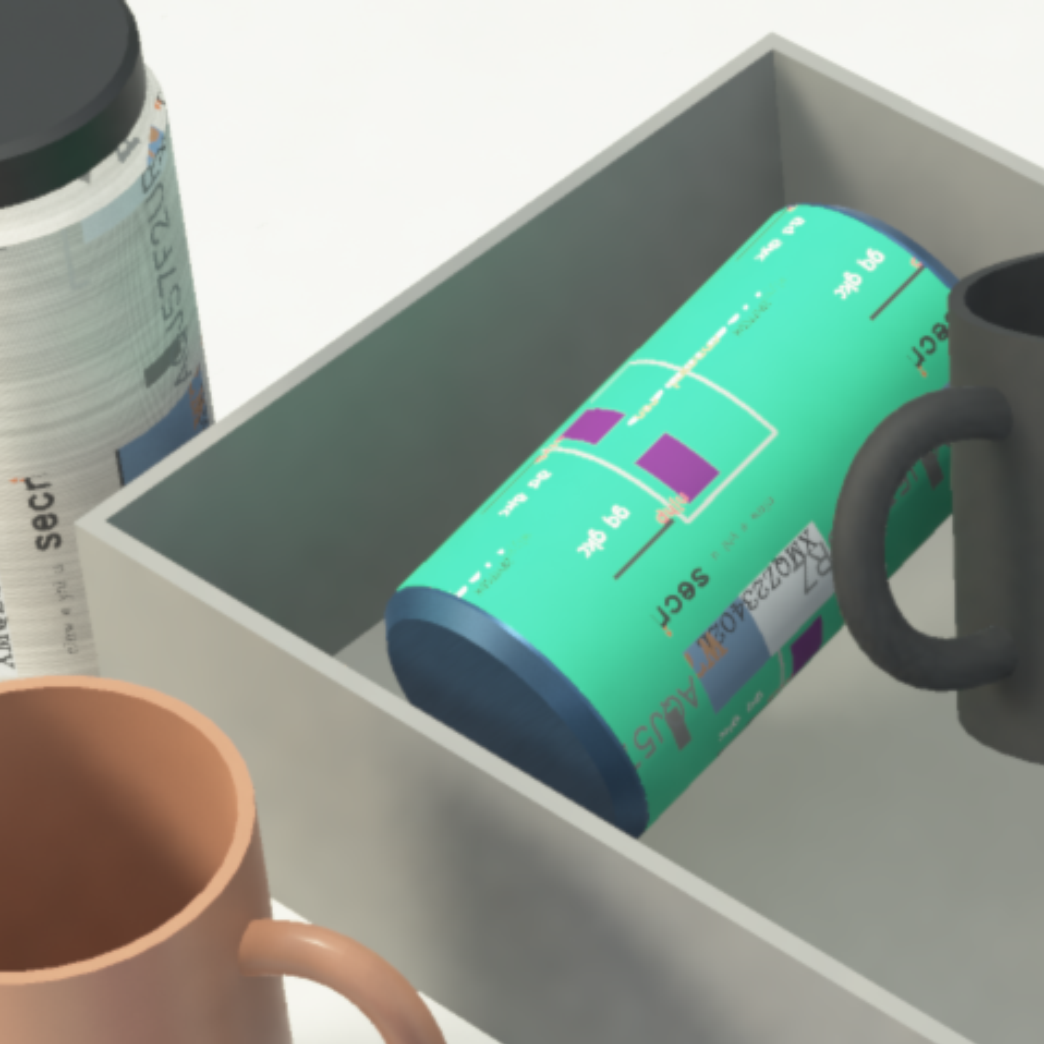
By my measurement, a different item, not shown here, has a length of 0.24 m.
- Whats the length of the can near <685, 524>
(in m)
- 0.13 m.
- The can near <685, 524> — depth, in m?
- 1.29 m.
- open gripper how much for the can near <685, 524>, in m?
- 0.06 m.
